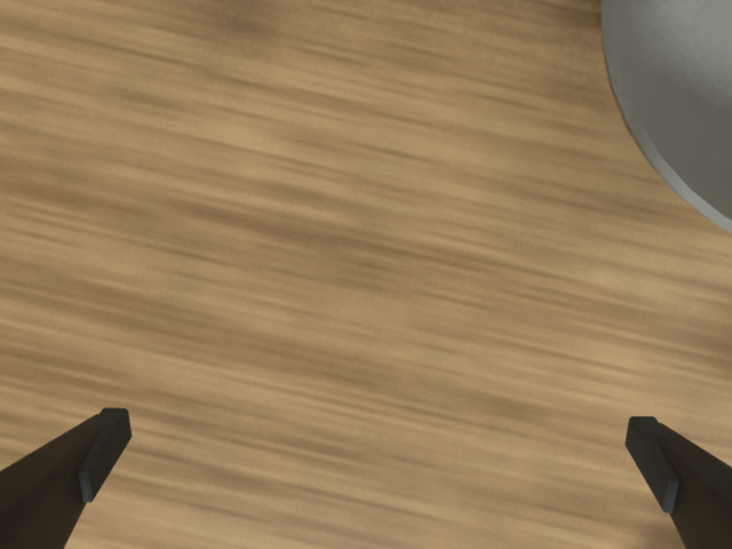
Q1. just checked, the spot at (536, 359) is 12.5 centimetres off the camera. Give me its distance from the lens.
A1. 12.5 centimetres

